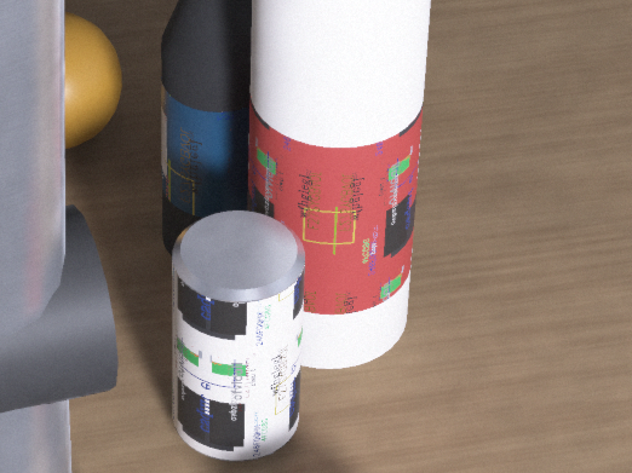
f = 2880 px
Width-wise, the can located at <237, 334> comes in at 0.06 m.
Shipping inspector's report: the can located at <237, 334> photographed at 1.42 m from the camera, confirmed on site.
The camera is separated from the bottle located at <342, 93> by 1.41 m.
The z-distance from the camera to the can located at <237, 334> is 1.42 m.
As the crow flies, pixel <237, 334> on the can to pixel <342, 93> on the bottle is 0.13 m.
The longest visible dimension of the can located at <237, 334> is 0.13 m.
